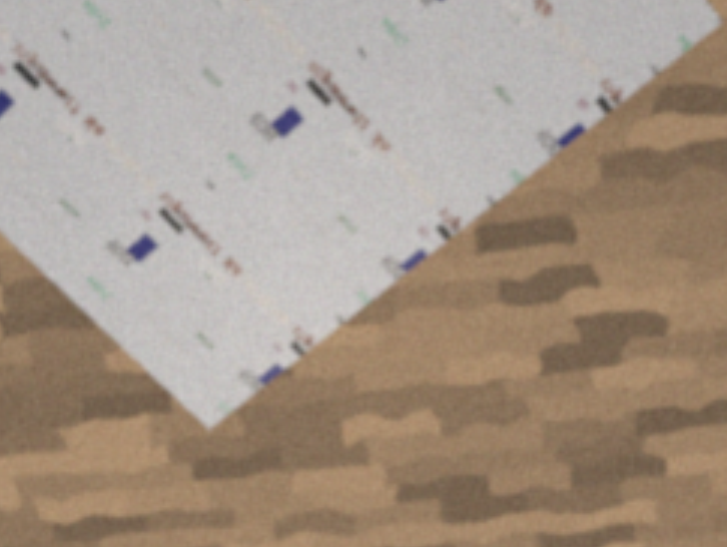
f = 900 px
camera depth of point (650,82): 391 mm
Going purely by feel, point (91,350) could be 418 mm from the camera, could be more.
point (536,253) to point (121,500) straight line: 239 mm
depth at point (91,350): 425 mm
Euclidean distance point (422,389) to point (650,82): 175 mm
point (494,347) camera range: 437 mm
